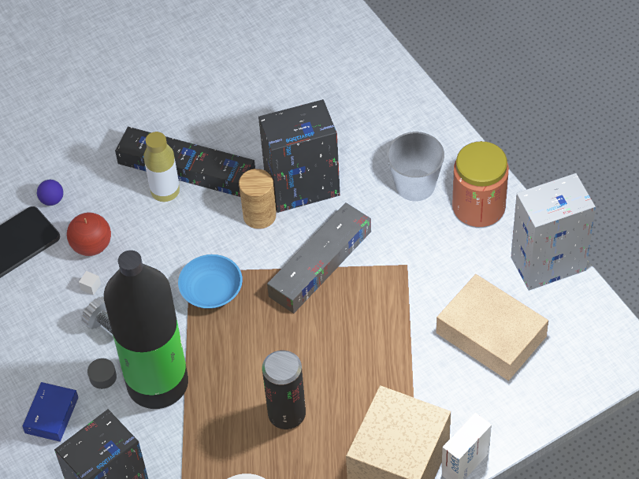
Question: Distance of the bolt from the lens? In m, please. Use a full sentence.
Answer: The camera is separated from the bolt by 2.5 meters.

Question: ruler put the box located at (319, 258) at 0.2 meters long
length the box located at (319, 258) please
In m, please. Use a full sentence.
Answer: Along its longest axis, the box located at (319, 258) measures 0.2 meters.

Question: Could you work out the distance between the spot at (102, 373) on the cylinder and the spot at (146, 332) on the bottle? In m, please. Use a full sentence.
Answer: From the spot at (102, 373) on the cylinder to the spot at (146, 332) on the bottle it is 0.2 meters.

